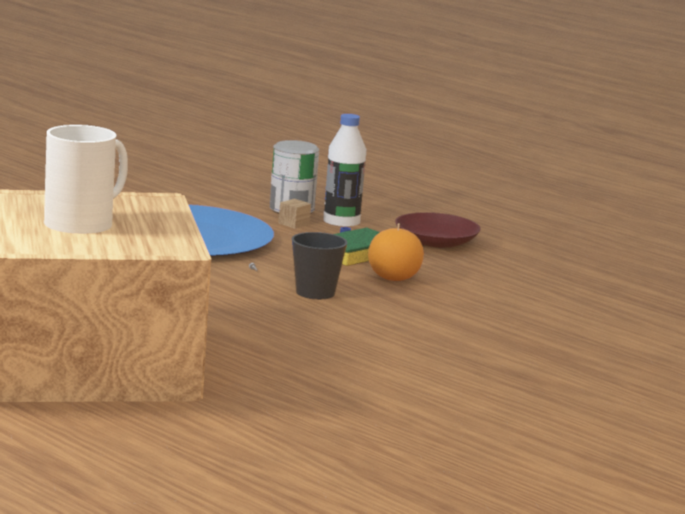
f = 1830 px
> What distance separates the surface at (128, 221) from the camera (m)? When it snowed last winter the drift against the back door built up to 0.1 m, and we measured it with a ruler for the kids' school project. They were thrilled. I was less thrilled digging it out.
approx. 2.27 m
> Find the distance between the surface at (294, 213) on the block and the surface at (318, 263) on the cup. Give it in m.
approx. 0.35 m
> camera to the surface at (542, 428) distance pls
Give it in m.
approx. 2.2 m
